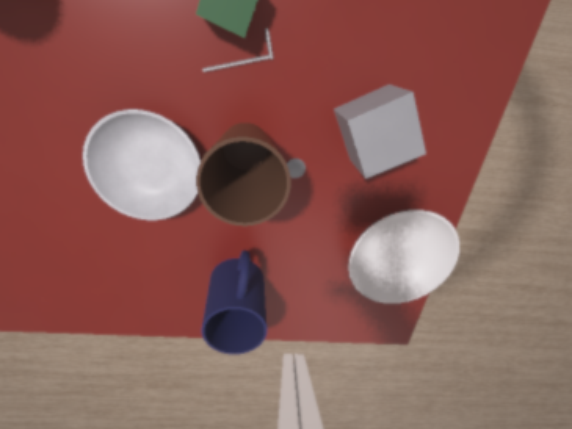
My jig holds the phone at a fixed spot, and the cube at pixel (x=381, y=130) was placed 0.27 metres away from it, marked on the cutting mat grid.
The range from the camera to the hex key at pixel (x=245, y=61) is 0.283 metres.
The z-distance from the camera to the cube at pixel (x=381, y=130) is 0.27 metres.
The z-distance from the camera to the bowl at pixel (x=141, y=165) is 0.311 metres.
